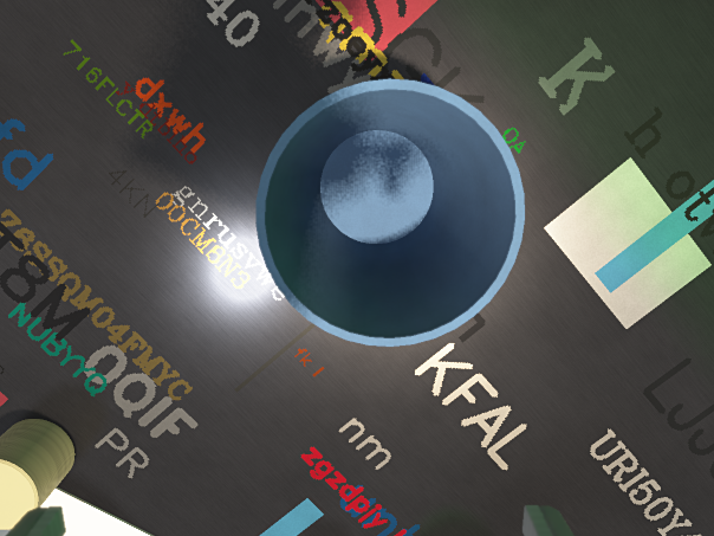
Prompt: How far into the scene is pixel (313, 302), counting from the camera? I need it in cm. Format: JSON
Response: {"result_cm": 20.3}

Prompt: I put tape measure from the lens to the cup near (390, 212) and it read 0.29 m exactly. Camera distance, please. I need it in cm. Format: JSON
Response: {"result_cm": 29}

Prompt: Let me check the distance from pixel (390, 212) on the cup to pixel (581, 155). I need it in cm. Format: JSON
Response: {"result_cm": 9.9}

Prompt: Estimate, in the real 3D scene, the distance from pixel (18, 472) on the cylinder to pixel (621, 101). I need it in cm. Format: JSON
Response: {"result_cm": 34.7}

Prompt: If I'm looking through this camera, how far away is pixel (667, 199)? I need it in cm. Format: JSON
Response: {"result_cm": 29.4}

